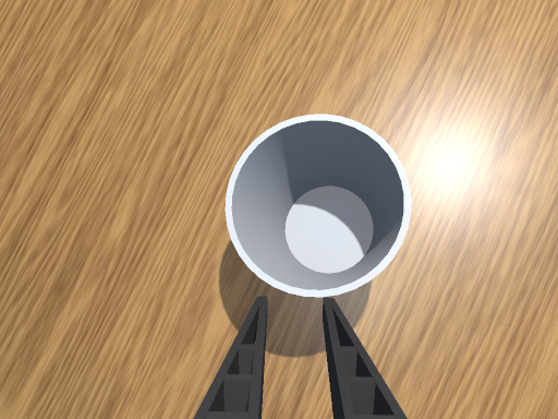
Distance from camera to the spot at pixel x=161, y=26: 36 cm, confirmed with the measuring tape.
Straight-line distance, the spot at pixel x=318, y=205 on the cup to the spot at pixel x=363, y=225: 2.9 cm.
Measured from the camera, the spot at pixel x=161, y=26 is 36 cm away.
